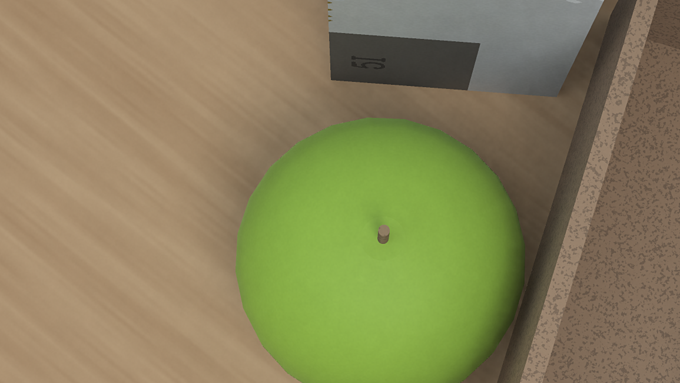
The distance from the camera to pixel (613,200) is 42 centimetres.
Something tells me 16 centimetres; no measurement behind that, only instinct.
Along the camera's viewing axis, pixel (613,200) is 42 centimetres out.
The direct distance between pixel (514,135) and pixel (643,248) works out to 4.5 centimetres.
